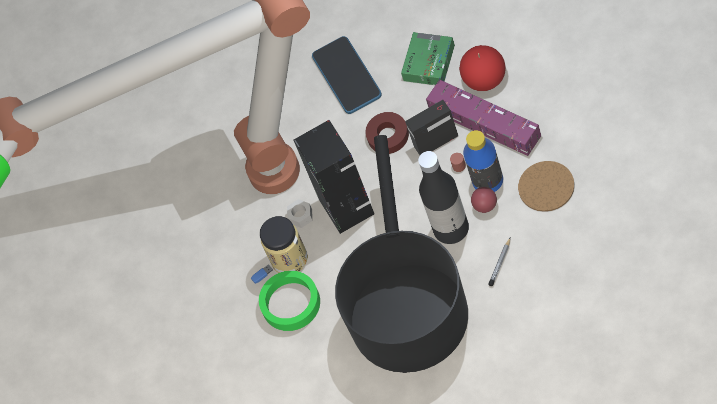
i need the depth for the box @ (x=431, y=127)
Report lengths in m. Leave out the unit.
4.03

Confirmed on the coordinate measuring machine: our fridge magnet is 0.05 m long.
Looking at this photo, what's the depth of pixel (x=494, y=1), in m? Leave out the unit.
4.21

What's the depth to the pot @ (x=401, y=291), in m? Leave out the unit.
3.97

